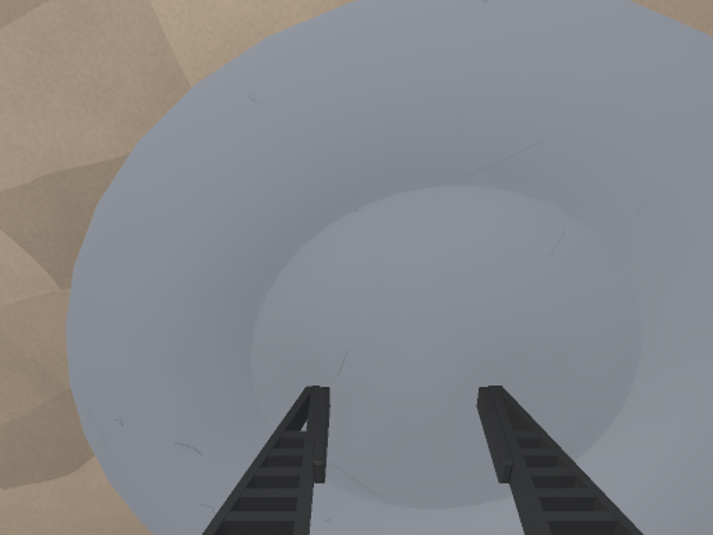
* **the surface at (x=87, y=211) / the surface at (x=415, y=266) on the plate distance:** 7cm
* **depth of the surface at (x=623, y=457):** 13.2cm
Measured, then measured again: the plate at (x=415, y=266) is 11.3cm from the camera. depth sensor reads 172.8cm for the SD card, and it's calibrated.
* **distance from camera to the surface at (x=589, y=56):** 8.5cm
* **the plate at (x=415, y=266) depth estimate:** 11.3cm
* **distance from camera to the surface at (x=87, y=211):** 11.2cm
